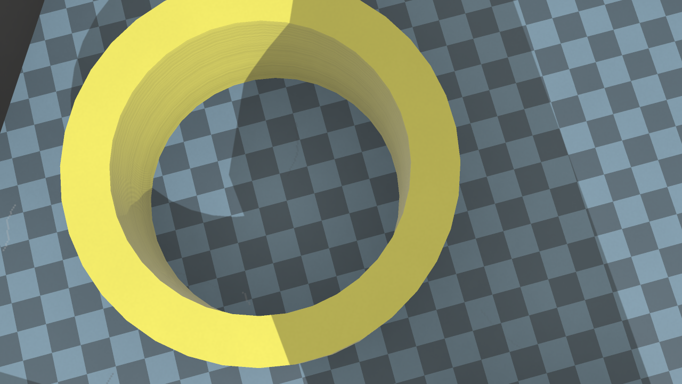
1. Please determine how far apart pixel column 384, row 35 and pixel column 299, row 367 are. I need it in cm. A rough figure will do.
10
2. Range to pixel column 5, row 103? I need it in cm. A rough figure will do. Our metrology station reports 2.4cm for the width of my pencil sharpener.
27
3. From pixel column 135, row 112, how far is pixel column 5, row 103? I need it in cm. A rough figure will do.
6
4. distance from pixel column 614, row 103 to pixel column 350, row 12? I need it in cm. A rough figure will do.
10
